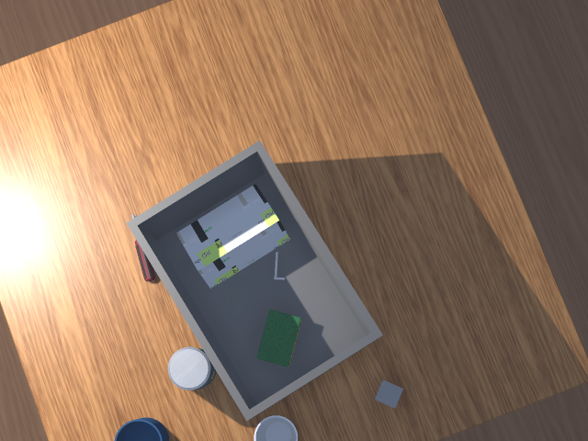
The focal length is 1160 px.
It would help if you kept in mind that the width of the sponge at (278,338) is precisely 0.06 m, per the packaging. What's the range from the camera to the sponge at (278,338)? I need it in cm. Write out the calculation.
Physical size = 6.0 cm, as given
Edges: (263, 333), (294, 342)
Size in the image = √((294 - 263)² + (342 - 333)²) = 32 px
Depth = focal length · physical size / size in the image = 1160 · 6.0 / 32 = 217.5 cm
